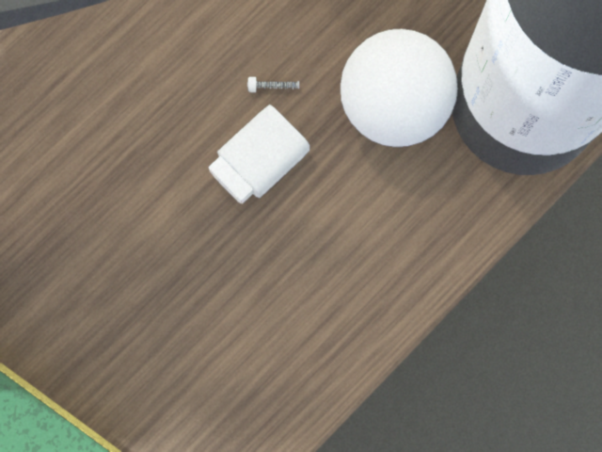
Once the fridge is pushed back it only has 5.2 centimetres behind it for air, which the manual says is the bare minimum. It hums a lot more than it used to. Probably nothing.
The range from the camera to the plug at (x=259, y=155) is 50.9 centimetres.
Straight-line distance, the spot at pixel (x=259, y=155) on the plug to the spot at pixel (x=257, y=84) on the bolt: 4.4 centimetres.
